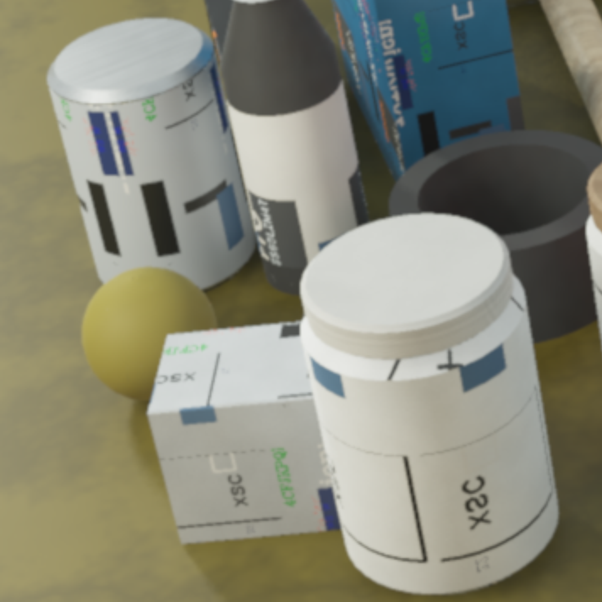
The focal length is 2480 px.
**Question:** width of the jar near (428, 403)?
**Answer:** 80 millimetres

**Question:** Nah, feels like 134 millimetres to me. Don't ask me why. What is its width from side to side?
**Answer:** 80 millimetres

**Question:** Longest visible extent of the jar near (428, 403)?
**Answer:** 140 millimetres

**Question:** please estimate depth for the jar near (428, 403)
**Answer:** 871 millimetres

